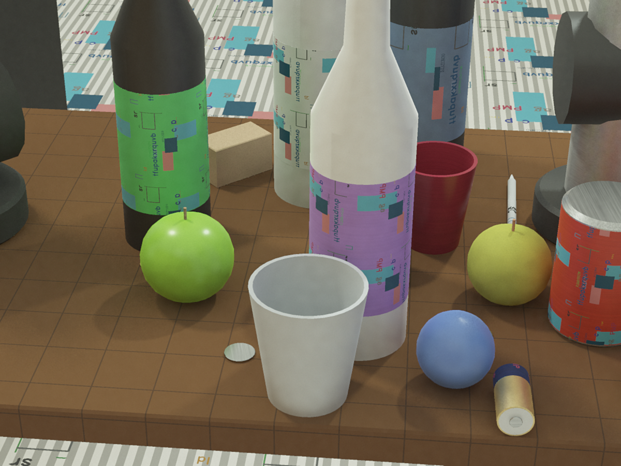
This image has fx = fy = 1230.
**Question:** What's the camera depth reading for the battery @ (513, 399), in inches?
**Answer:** The depth of the battery @ (513, 399) is 33.3 inches.

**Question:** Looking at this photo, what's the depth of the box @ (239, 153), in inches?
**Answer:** The distance from the camera to the box @ (239, 153) is 45.8 inches.

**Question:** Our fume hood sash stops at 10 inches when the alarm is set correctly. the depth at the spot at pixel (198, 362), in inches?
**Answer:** The depth of the spot at pixel (198, 362) is 36.4 inches.

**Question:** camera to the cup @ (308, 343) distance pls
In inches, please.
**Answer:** Seen from the camera, the cup @ (308, 343) lies at a depth of 32.5 inches.

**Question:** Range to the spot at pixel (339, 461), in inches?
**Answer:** Seen from the camera, the spot at pixel (339, 461) lies at a depth of 74.9 inches.

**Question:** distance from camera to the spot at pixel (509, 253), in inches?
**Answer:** Relative to the camera, the spot at pixel (509, 253) sits at a depth of 37.7 inches.

